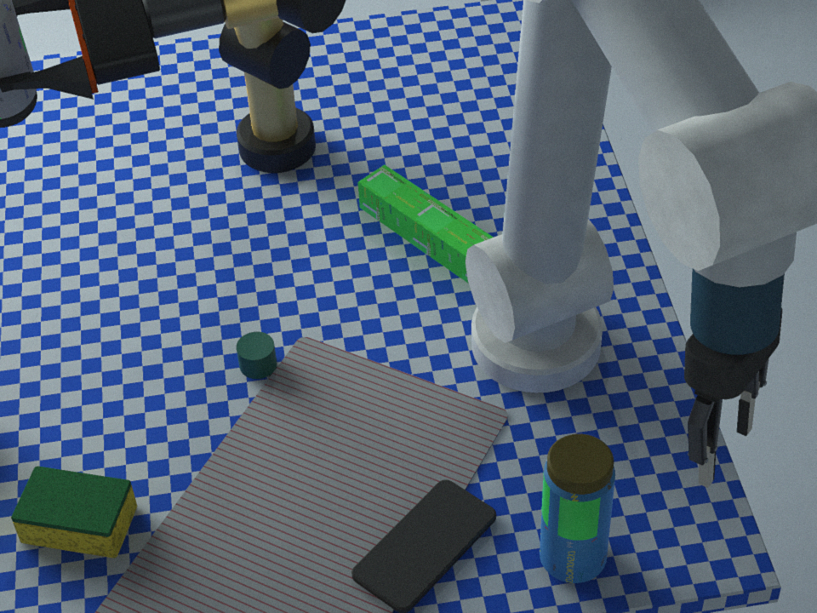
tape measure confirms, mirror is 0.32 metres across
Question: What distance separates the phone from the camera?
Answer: about 1.41 metres

